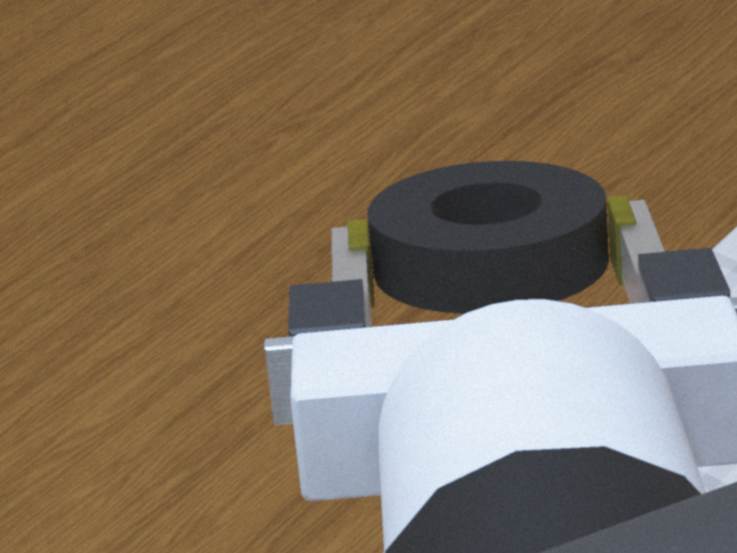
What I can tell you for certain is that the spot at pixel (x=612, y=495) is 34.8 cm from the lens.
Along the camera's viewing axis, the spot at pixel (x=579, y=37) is 219 cm out.
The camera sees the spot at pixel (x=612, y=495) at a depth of 34.8 cm.
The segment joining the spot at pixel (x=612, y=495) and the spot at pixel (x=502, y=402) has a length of 4.6 cm.
